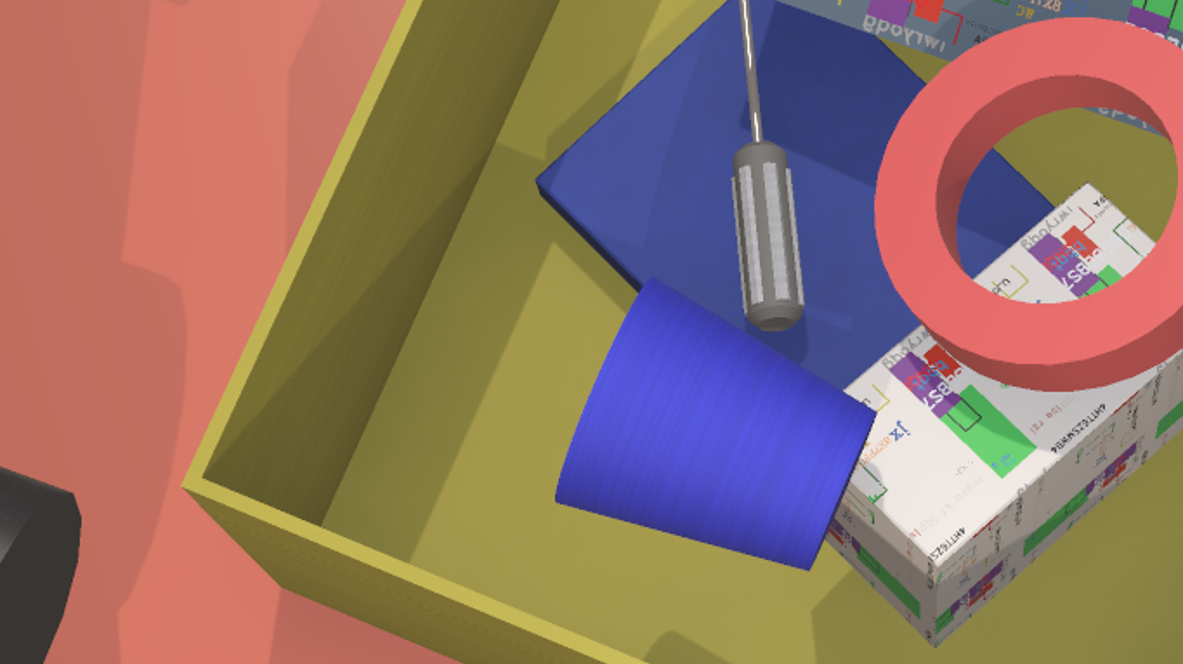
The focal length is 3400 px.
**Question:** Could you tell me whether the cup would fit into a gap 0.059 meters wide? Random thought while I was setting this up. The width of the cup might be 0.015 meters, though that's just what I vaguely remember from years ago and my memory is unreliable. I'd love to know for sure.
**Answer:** No.

